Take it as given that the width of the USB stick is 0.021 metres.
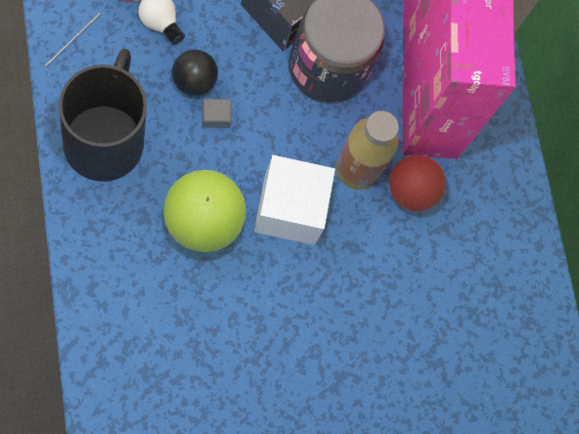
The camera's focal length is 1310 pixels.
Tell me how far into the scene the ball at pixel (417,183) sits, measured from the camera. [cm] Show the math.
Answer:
True size: about 5.4 cm
Opposite edges: (389, 182), (445, 182)
Size in pixels = 445 - 389 = 56 px
Depth = focal length * true size / size in pixels = 1310 * 5.4 / 56 = 126.3 cm
